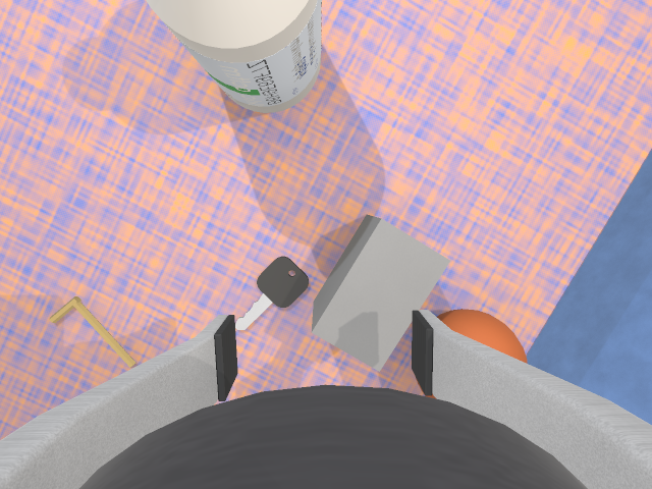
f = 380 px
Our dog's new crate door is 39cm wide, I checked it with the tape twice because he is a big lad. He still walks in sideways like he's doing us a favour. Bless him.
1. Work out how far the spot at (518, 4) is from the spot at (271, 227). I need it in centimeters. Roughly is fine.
about 18cm
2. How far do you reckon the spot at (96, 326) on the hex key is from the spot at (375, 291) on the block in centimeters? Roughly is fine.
about 17cm
